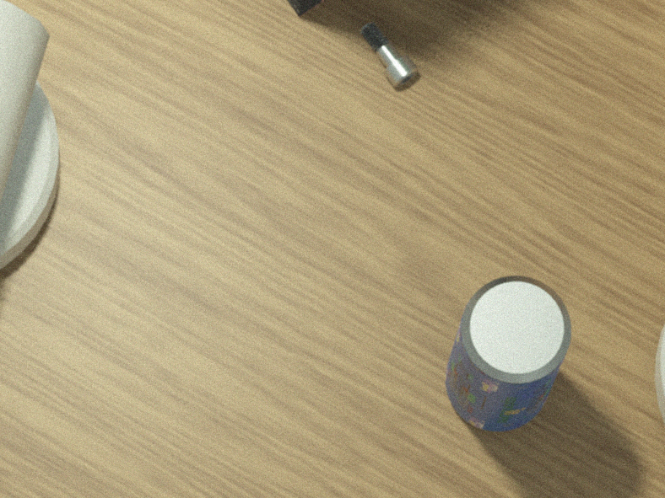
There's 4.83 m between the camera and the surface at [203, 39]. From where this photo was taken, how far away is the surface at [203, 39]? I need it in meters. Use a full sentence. Seen from the camera, the surface at [203, 39] lies at a depth of 4.83 m.
